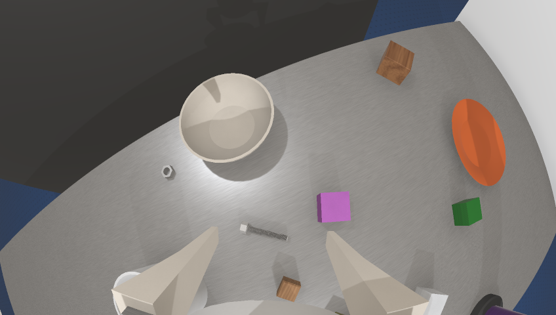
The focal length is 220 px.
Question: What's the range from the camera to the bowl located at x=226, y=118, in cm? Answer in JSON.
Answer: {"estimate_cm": 28.5}

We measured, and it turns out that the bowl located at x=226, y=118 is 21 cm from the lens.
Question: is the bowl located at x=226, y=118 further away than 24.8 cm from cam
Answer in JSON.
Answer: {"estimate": false}

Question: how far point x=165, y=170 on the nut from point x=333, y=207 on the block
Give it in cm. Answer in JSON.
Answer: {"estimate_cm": 16.2}

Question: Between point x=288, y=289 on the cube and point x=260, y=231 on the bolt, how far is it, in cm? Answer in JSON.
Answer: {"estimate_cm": 5.5}

